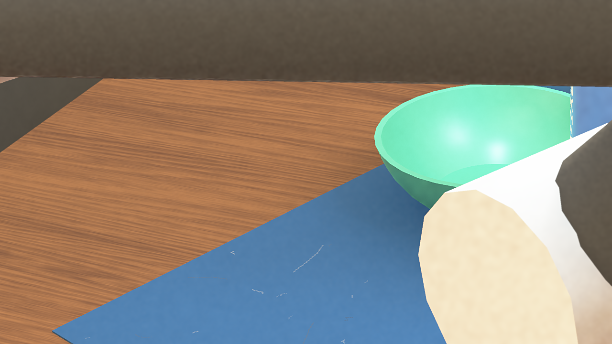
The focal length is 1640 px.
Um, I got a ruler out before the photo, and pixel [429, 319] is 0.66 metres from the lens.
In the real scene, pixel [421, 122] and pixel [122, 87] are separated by 0.195 metres, point to point.
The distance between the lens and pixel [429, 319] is 0.66 metres.
